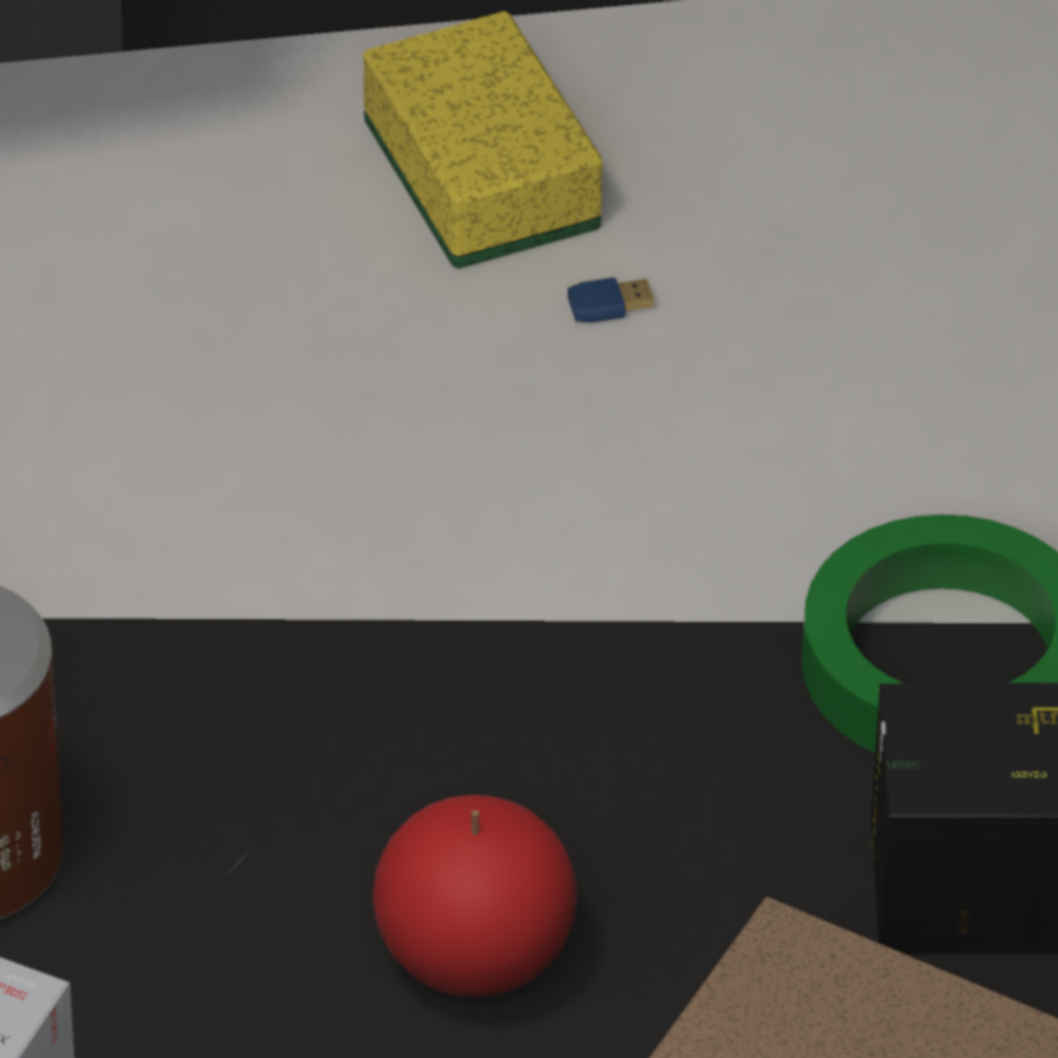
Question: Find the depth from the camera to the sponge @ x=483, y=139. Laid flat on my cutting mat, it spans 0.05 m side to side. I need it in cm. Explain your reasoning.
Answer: Physical span = 5.0 cm (given)
Edges: (405, 186), (559, 92)
Span in the image = √((559 - 405)² + (186 - 92)²) = 180 px
Focal length ≈ 6870 px
Depth = focal length × physical span / span in the image = 6870 × 5.0 / 180 = 190.8 cm
